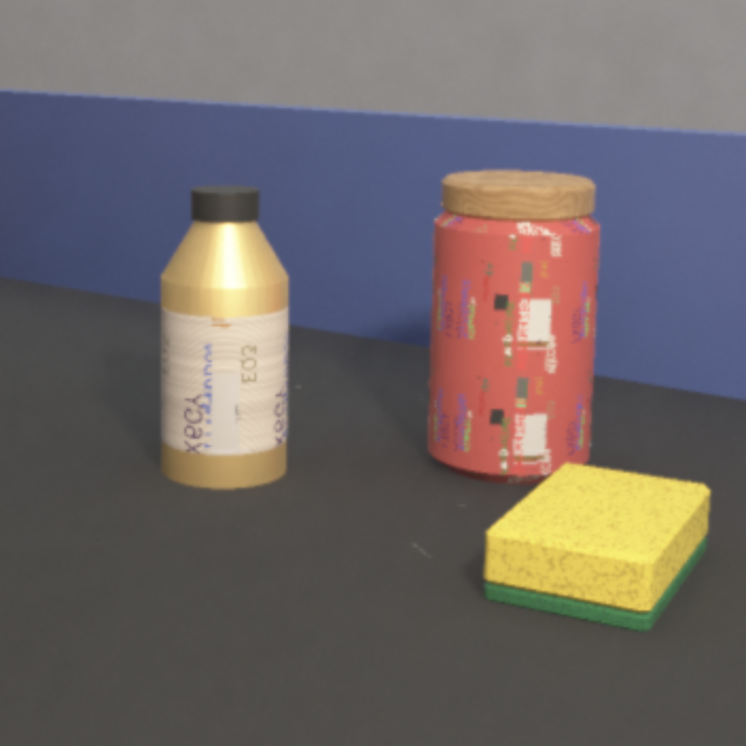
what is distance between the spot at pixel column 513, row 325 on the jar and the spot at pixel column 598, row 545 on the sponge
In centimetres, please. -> 14.7 centimeters
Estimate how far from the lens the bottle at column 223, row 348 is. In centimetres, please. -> 63.1 centimeters
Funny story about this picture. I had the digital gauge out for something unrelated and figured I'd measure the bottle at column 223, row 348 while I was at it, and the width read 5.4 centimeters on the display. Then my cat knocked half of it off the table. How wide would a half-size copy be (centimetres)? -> 2.7 centimeters
